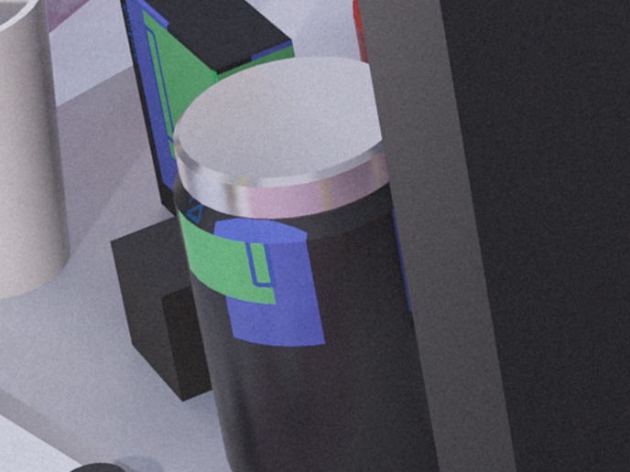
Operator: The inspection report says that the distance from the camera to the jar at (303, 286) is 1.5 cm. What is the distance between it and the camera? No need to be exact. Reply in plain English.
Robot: Roughly 1.5 m. The 1.5 cm figure must have the wrong number or unit.
